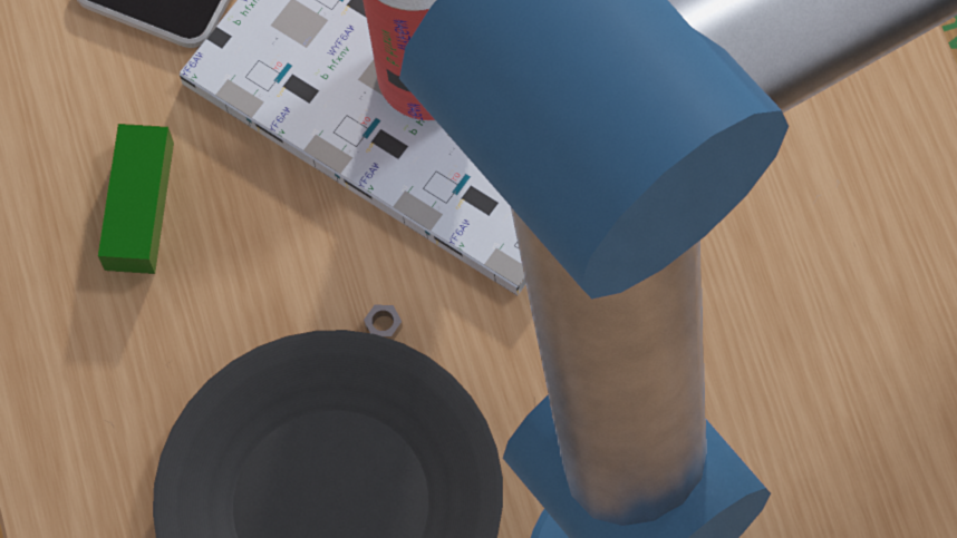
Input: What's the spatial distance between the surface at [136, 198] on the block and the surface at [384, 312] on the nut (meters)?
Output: roughly 0.13 m
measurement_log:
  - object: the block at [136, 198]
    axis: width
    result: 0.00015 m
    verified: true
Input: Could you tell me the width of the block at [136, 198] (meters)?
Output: I think there's been a mix-up: it looks like 0.03 m, not 0.00015 m.
